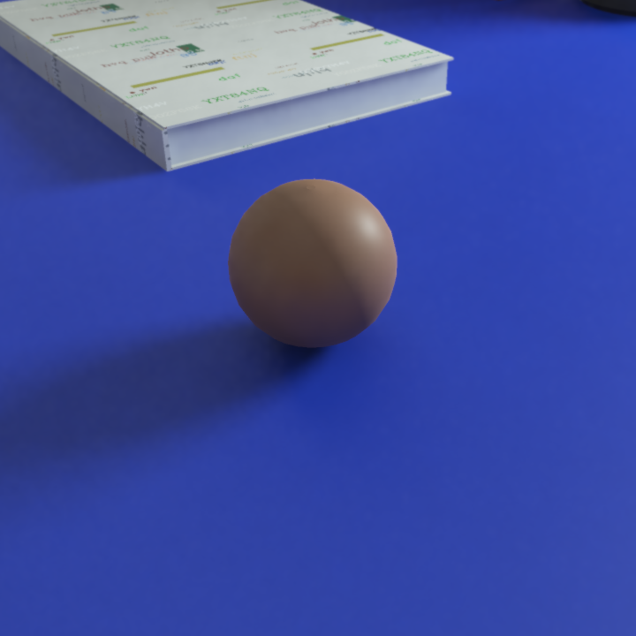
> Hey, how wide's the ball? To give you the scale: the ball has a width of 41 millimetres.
41 millimetres
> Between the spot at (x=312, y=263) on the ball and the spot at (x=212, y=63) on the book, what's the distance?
It comes to 202 millimetres.
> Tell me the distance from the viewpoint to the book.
The camera is 367 millimetres from the book.
